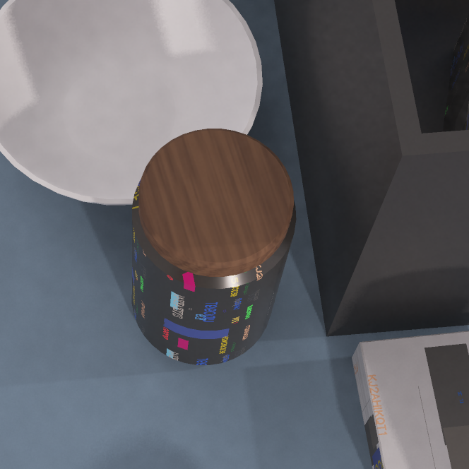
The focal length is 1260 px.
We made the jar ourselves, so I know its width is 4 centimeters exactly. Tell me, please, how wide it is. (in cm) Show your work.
True size = 4.0 cm (given)
So the width is 4.0 cm.
